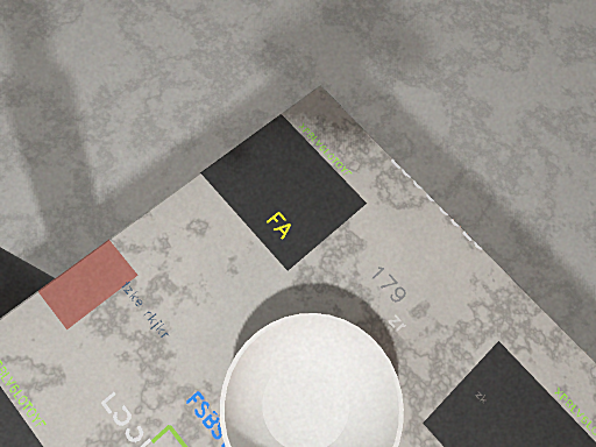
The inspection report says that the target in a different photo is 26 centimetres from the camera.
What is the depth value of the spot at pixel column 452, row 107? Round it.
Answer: approximately 138 centimetres
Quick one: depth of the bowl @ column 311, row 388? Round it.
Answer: approximately 36 centimetres
